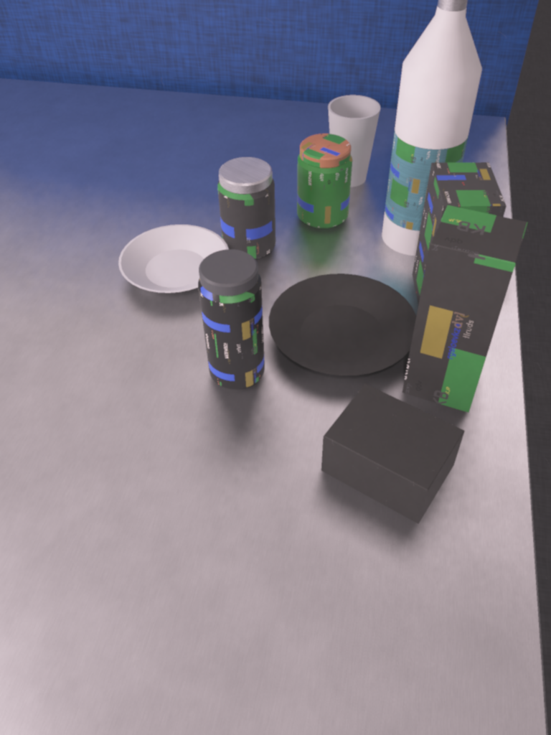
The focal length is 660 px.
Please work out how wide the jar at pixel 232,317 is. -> approx. 0.06 m
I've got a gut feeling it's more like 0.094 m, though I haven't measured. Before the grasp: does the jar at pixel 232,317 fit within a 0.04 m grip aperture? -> nope
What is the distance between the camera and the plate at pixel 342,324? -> approx. 0.793 m
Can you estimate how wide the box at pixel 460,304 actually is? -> approx. 0.073 m
